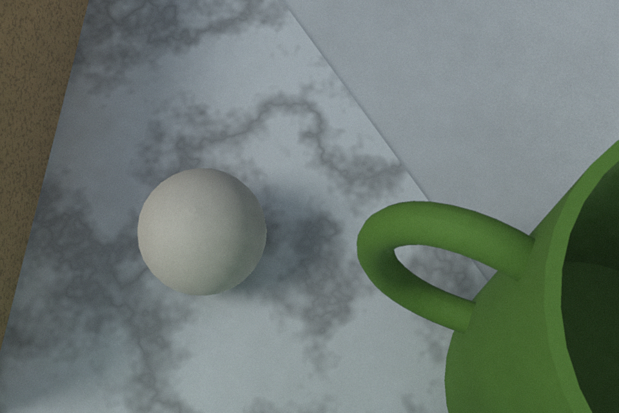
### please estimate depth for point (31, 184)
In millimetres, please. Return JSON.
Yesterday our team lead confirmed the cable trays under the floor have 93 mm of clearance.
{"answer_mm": 247}

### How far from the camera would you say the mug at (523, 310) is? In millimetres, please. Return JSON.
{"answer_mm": 143}

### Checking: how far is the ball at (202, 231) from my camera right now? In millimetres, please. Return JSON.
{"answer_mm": 209}

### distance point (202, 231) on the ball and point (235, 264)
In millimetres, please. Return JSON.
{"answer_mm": 15}

